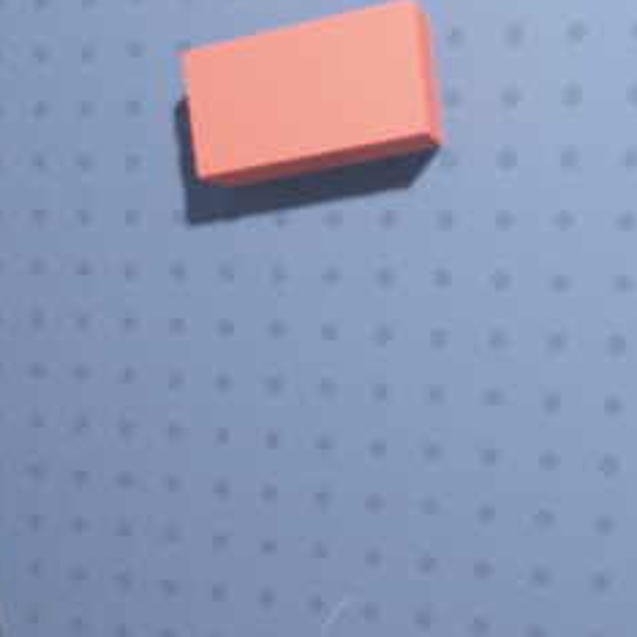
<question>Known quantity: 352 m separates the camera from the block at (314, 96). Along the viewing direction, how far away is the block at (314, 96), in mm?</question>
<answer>About 352 mm, going by the photo. Is 352 m a typo?</answer>
